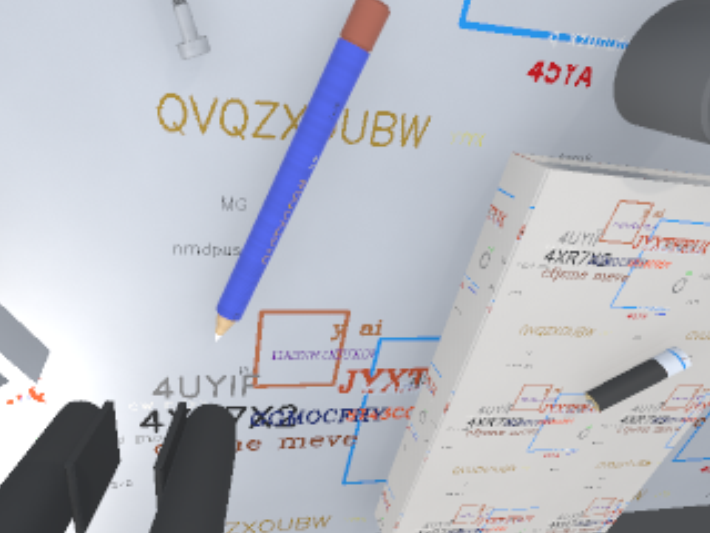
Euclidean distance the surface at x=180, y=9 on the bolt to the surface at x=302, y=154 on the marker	5.5 cm
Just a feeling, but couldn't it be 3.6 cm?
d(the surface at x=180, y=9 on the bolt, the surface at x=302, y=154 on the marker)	5.5 cm
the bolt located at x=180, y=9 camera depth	13.6 cm
